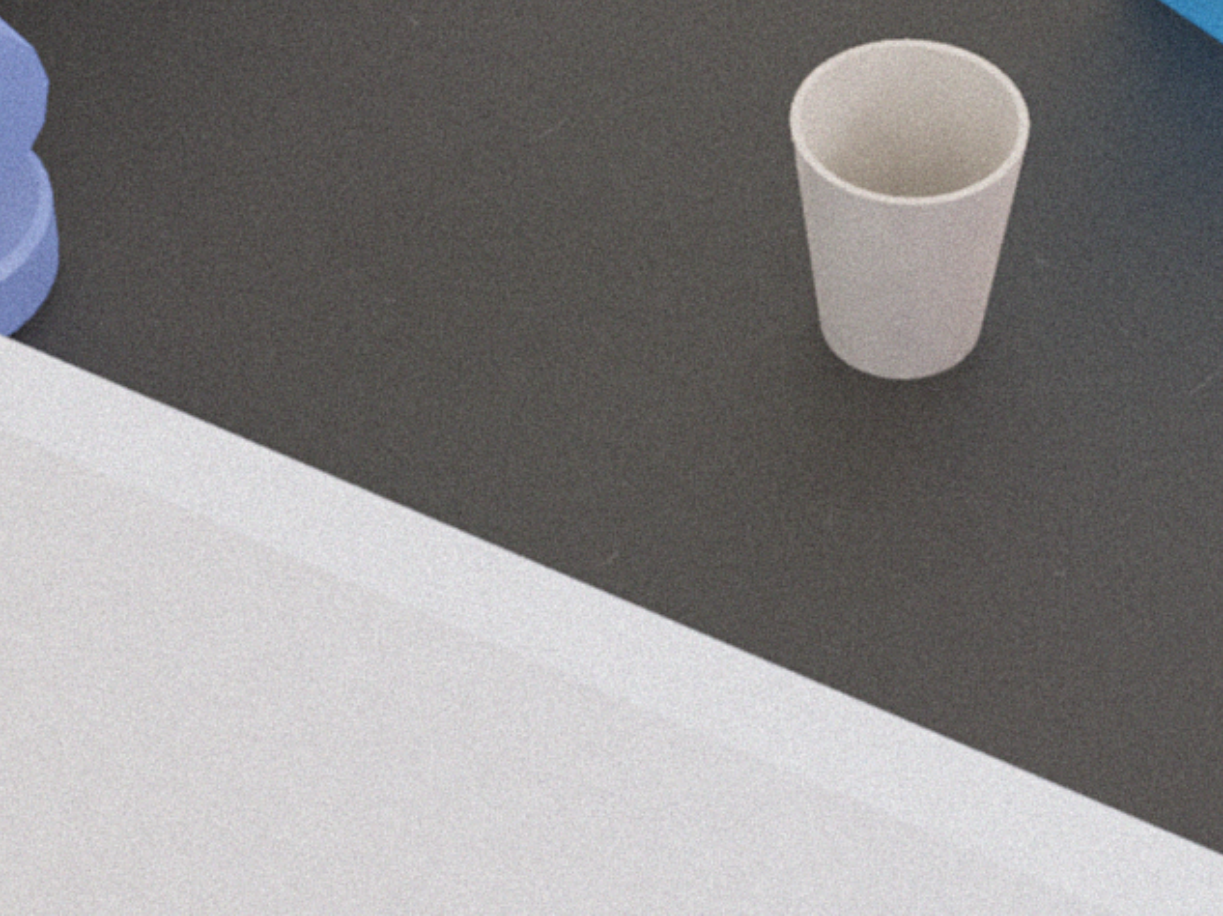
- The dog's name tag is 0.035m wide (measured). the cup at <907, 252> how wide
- It's about 0.07m across.
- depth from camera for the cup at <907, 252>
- Somewhere near 1.61m.
